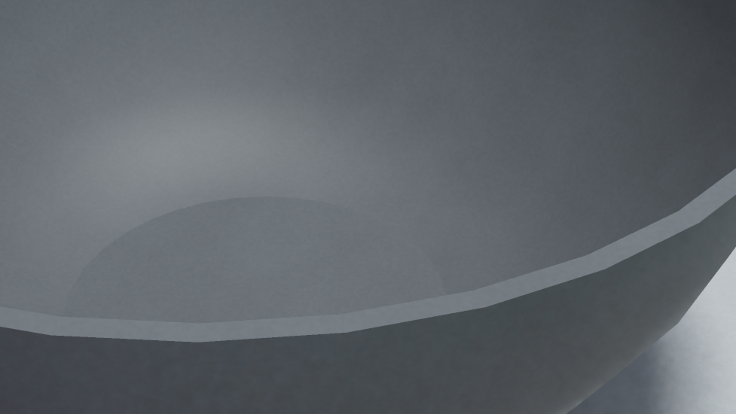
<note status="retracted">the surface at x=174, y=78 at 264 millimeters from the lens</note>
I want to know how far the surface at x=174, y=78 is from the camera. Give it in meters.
0.279 metres
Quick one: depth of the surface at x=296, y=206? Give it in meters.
0.266 metres
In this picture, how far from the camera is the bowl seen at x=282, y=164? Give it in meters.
0.275 metres
